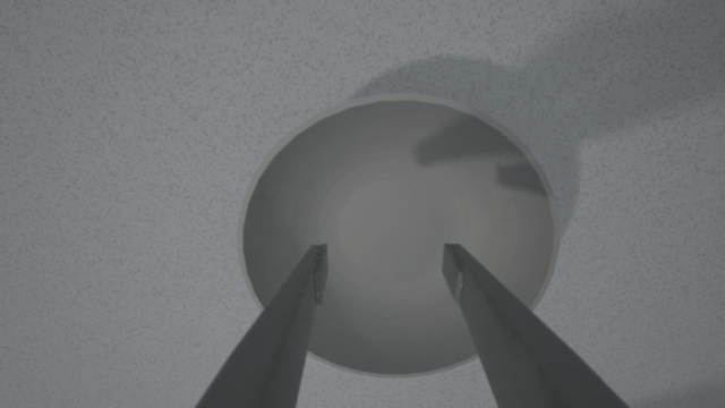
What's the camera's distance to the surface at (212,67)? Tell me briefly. The depth is 16.8 centimetres.
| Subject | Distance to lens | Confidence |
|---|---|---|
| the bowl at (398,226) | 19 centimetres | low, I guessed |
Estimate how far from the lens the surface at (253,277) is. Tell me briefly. Depth: 16.8 centimetres.
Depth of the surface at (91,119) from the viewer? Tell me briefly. Its depth is about 18.1 centimetres.
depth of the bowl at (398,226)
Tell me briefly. It's about 19.4 centimetres away.
